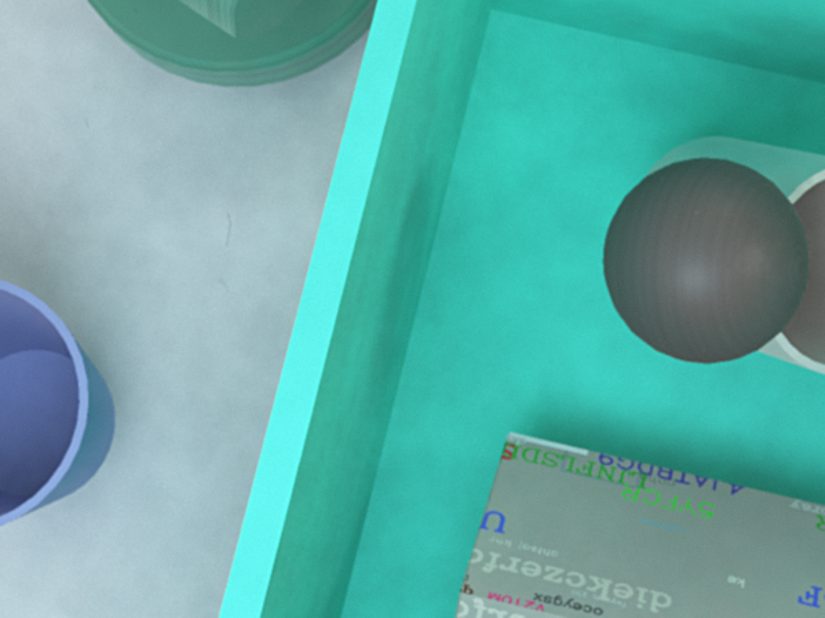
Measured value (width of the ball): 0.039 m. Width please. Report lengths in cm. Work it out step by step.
Real span: about 3.9 cm (given)
Answer: 3.9 cm
